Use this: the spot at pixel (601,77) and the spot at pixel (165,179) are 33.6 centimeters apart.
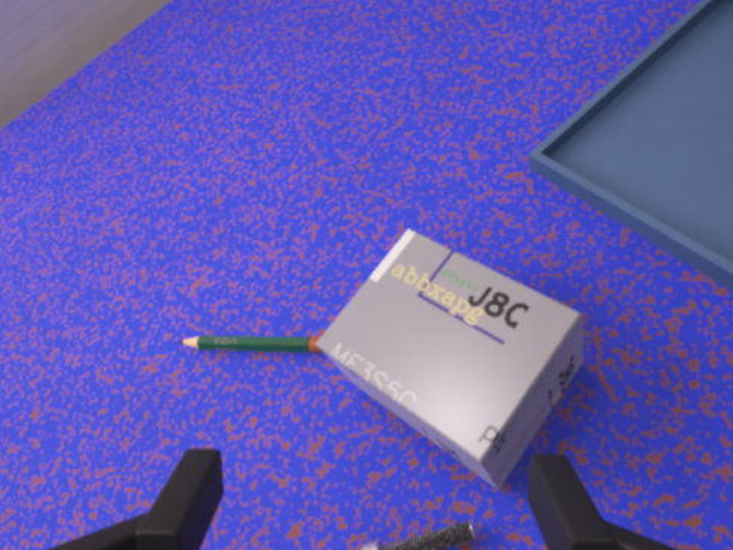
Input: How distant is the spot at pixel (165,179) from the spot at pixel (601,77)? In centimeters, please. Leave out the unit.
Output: 33.6
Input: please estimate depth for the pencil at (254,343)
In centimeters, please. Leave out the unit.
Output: 34.1
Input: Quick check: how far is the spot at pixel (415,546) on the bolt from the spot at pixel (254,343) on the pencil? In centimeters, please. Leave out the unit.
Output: 14.9
